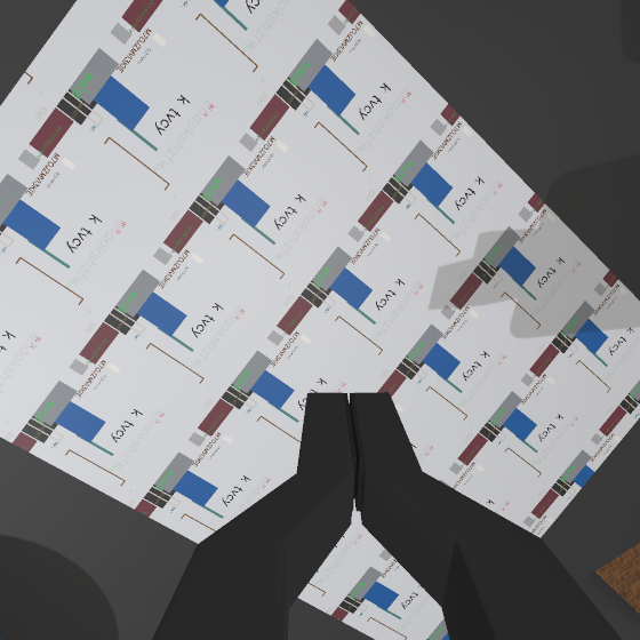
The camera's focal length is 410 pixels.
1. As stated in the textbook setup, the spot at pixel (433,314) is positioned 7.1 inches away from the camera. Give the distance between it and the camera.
7.1 inches from the camera.
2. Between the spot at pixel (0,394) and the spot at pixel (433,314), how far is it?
6.9 inches
